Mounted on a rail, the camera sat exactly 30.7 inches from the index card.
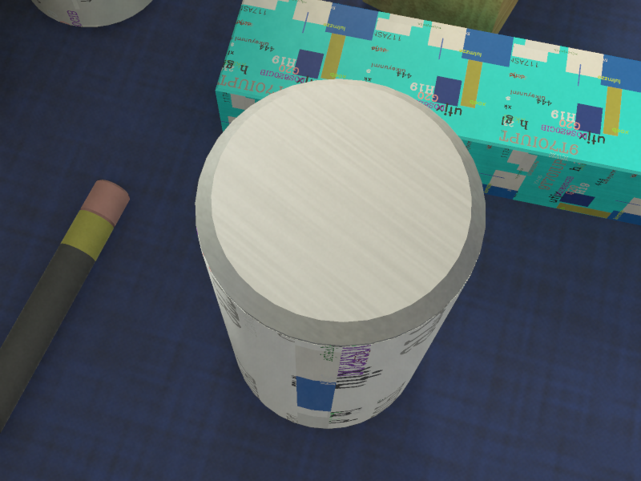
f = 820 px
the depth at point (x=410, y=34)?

approx. 11.8 inches

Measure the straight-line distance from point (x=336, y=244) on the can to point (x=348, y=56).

approx. 5.3 inches

